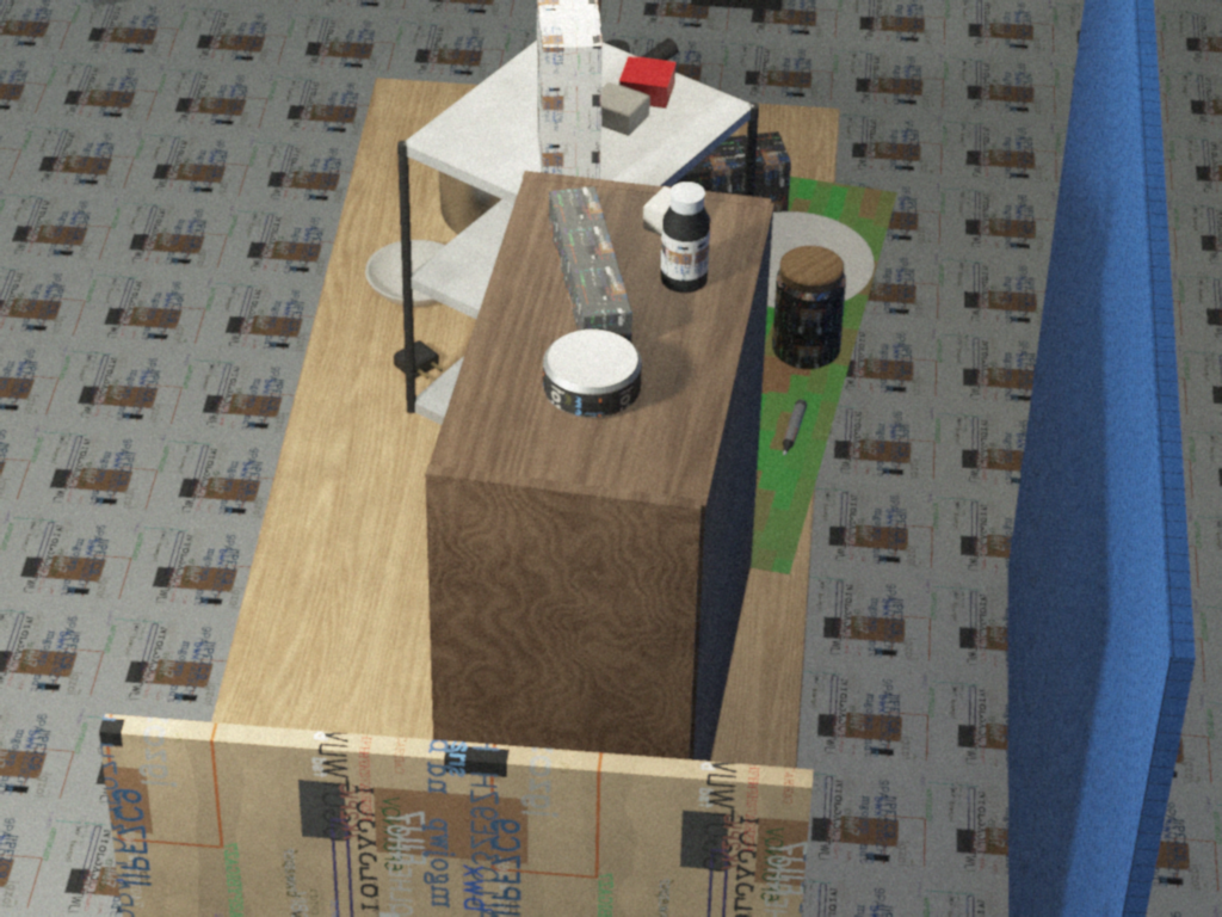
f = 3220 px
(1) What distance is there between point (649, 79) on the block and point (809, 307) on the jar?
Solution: 0.34m
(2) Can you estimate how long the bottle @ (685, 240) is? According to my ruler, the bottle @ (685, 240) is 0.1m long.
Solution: 0.1m
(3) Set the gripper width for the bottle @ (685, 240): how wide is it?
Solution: 0.04m
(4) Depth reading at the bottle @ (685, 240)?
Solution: 2.76m
